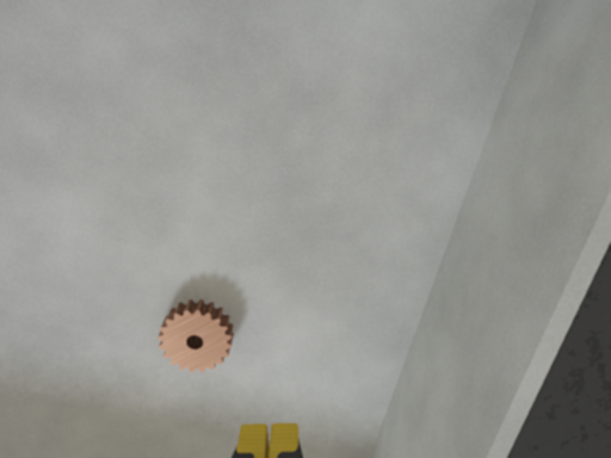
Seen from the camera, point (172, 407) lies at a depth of 24.5 centimetres.
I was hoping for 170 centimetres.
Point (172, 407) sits 24.5 centimetres from the camera.
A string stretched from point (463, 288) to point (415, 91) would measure 7.2 centimetres.
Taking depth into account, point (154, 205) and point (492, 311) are 12.8 centimetres apart.
